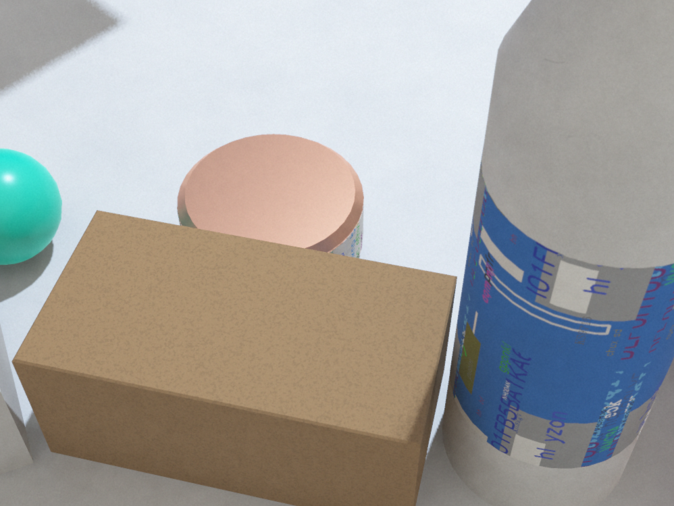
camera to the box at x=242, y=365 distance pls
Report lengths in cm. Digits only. 35
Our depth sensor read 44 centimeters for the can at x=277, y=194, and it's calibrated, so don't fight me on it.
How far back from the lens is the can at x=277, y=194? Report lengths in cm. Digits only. 44
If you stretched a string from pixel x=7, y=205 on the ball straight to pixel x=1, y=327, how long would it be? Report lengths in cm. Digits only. 5.4
